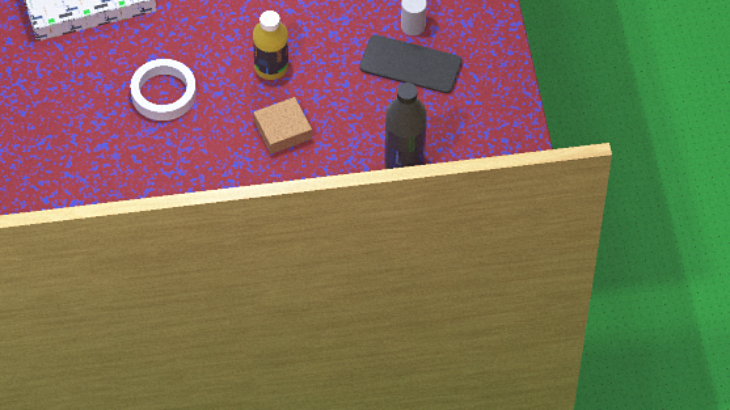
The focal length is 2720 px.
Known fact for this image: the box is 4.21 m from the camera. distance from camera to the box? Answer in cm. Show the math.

Depth = 421.0 cm, as given
There's nothing to calculate: the depth is 421.0 cm.
